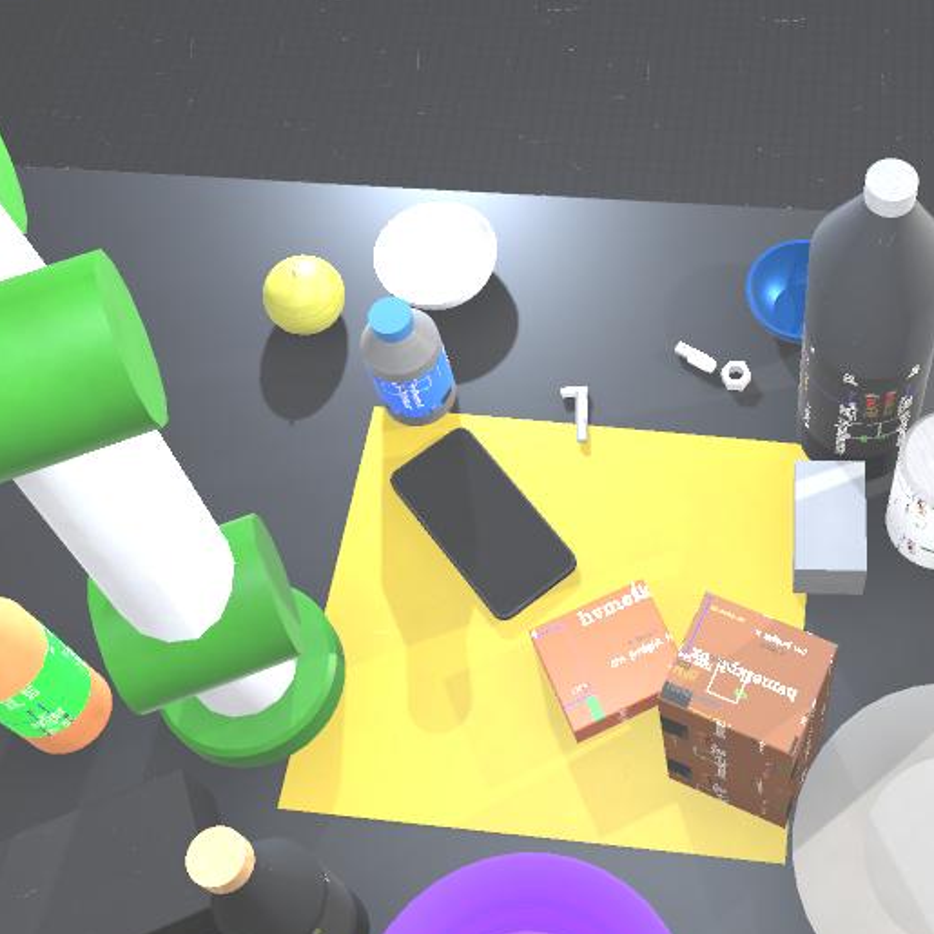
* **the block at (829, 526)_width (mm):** 50
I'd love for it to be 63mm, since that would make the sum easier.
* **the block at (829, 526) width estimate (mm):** 50
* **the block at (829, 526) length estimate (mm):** 92
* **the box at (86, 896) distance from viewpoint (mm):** 923
